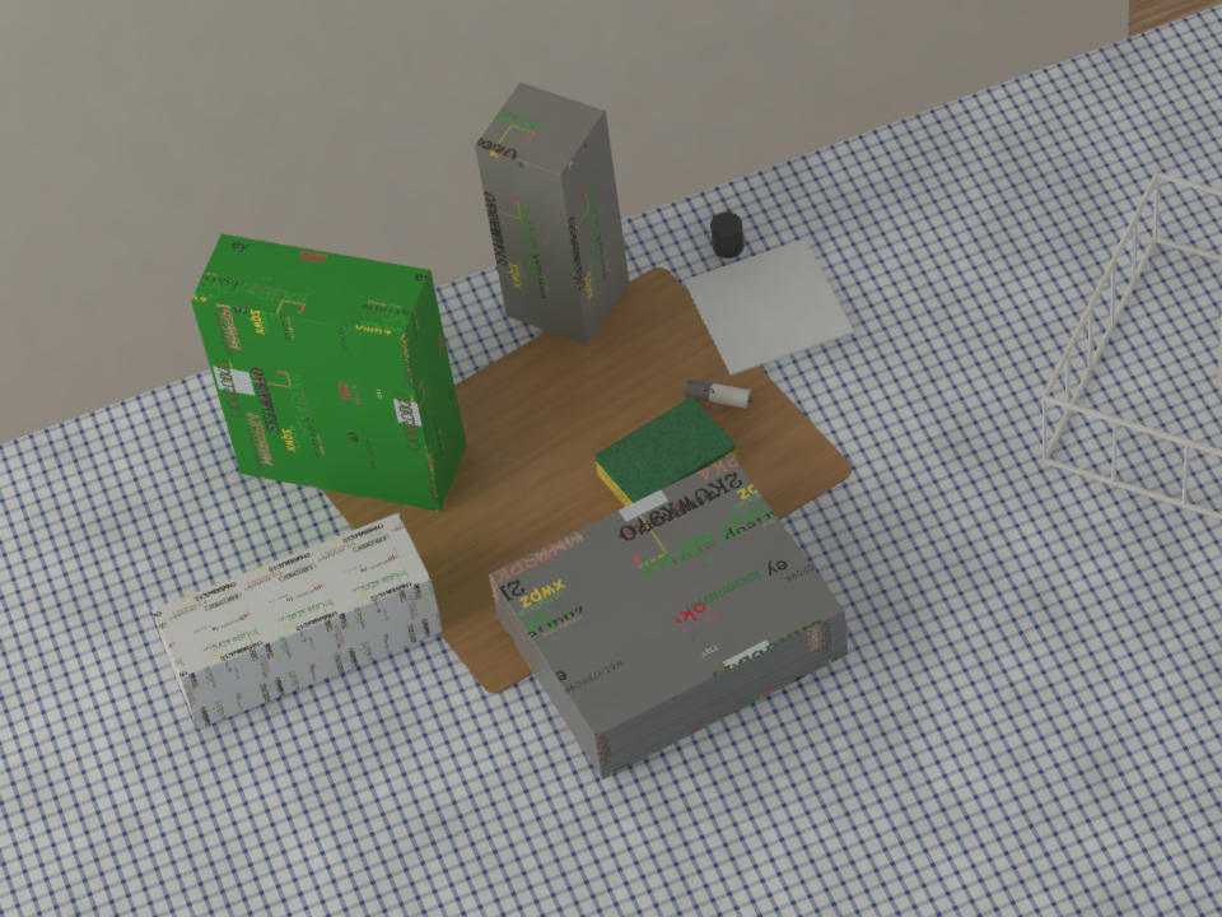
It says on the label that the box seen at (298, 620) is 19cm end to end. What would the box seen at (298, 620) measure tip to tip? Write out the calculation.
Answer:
Actual size: about 19.0 cm, as given
No estimate is needed, so the answer is 19.0 cm.
